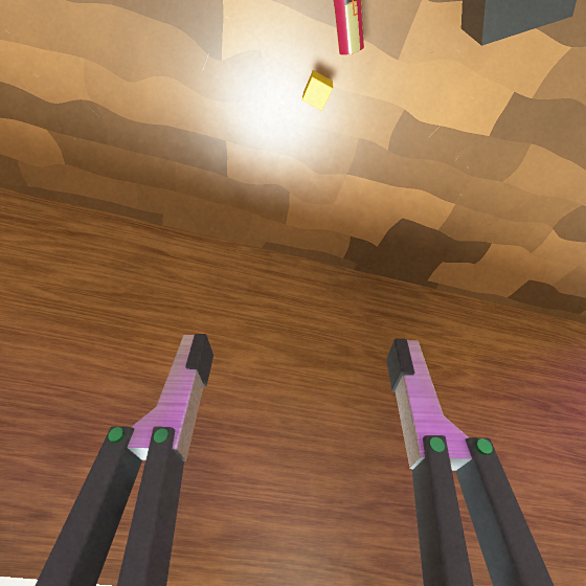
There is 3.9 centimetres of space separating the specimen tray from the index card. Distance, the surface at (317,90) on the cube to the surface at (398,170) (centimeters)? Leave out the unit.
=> 12.8
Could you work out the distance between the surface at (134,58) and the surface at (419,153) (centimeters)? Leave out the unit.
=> 29.4
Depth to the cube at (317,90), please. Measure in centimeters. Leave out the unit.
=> 29.3
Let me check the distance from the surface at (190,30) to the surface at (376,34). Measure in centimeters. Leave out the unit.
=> 16
